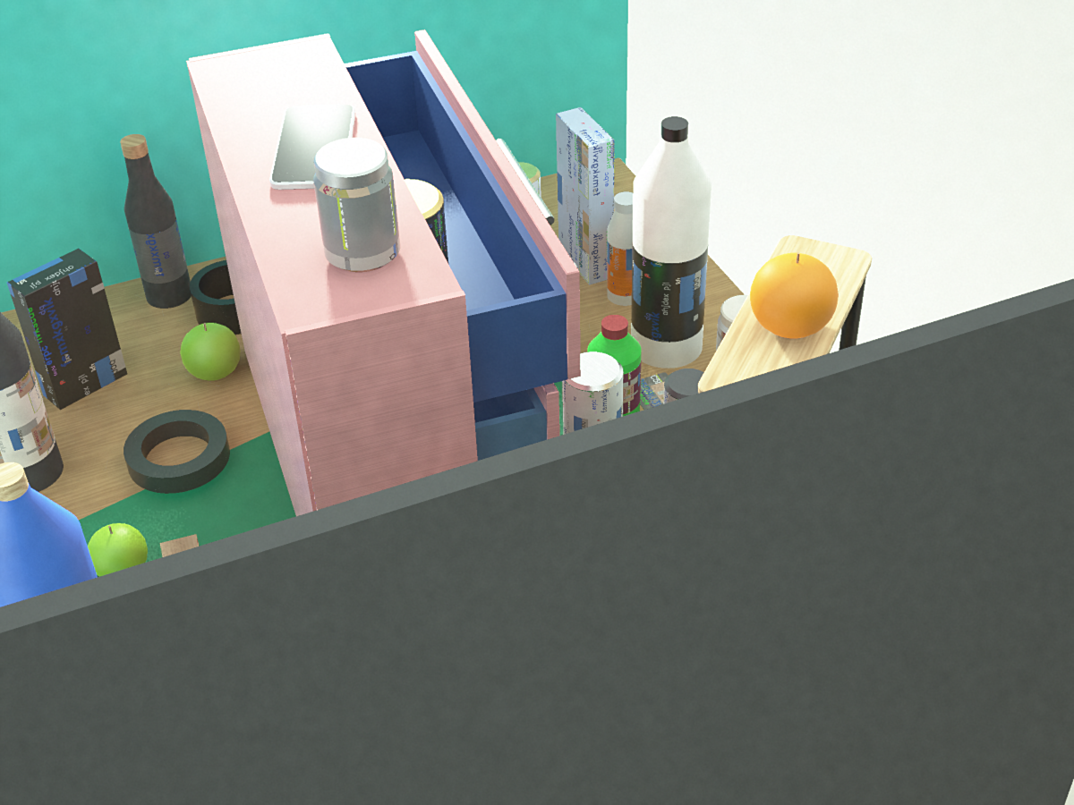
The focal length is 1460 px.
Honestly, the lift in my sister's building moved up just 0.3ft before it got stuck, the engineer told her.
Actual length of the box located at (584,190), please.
about 0.7ft

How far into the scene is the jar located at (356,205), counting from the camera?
about 4ft

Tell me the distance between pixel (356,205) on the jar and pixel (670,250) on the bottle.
about 1.8ft

